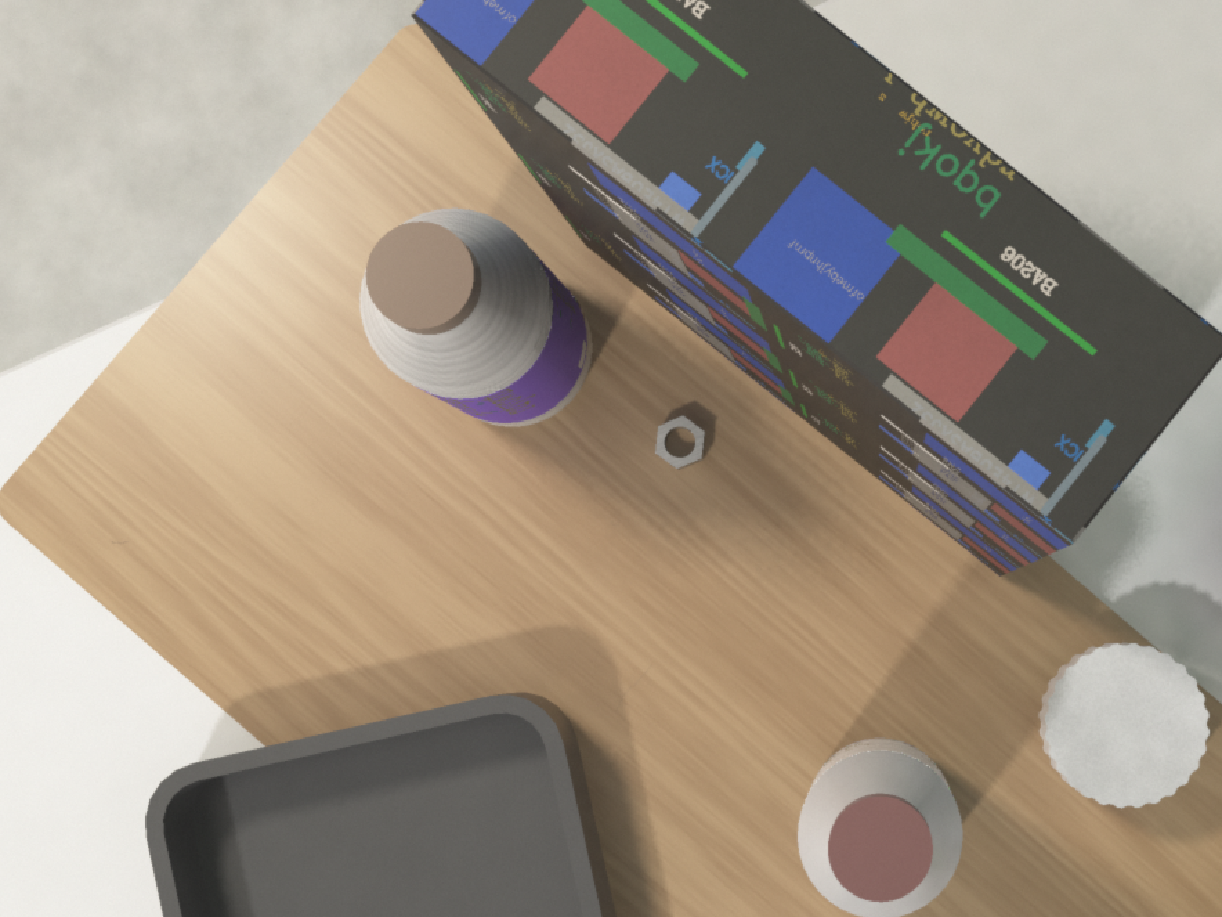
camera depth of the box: 50.9 cm.
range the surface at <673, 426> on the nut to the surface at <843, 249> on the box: 30.6 cm.
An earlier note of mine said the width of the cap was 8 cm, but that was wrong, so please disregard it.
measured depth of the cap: 78.4 cm.
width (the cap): 5.5 cm.
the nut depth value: 80.7 cm.
